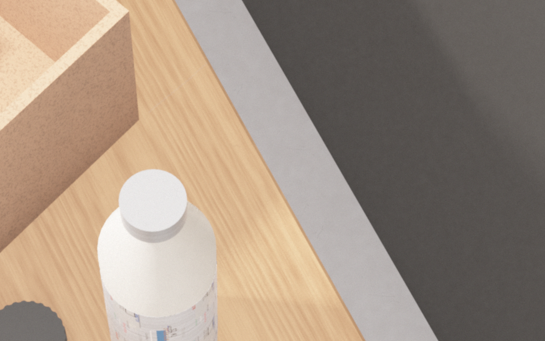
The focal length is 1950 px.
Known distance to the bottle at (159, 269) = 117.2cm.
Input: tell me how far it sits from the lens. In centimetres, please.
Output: The depth of the bottle at (159, 269) is 117.2 centimeters.
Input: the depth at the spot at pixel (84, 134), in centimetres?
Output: The range from the camera to the spot at pixel (84, 134) is 136.2 centimeters.
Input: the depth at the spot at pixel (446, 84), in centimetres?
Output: Relative to the camera, the spot at pixel (446, 84) sits at a depth of 184.6 centimeters.
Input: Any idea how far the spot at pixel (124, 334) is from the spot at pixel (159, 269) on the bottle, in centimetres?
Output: In the real scene, the spot at pixel (159, 269) on the bottle and the spot at pixel (124, 334) are separated by 10.6 centimeters, point to point.
